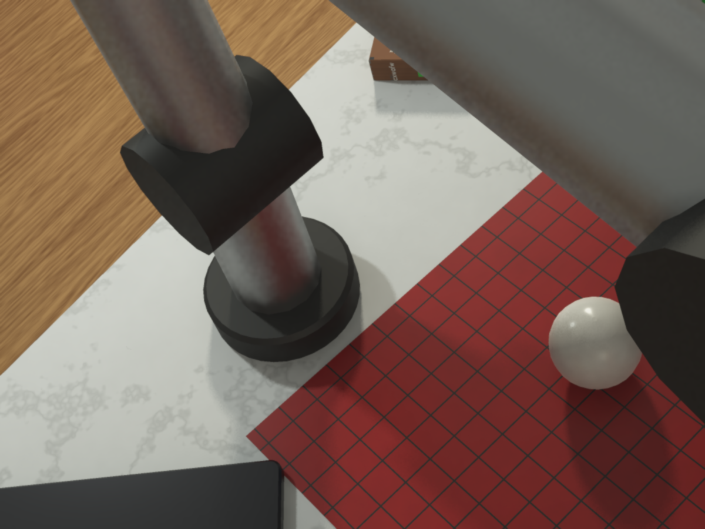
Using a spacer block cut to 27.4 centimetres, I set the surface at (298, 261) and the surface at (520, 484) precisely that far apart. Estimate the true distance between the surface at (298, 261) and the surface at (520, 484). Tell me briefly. From the surface at (298, 261) to the surface at (520, 484) it is 27.4 centimetres.
